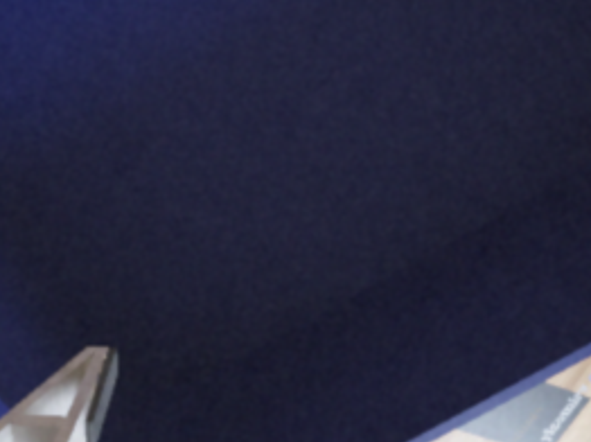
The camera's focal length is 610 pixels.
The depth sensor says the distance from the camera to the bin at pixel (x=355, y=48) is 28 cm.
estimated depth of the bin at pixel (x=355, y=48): 28 cm
